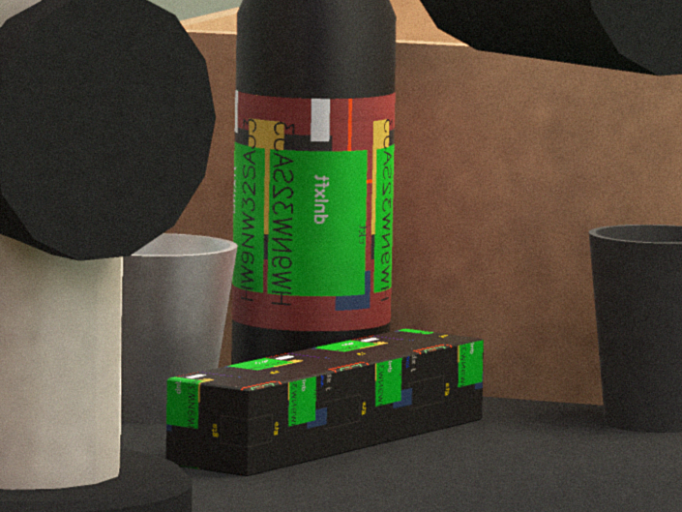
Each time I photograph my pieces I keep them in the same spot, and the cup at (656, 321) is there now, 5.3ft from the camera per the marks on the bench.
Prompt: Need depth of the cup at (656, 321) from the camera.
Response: 5.3ft

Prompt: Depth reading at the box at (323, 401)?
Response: About 5.1ft

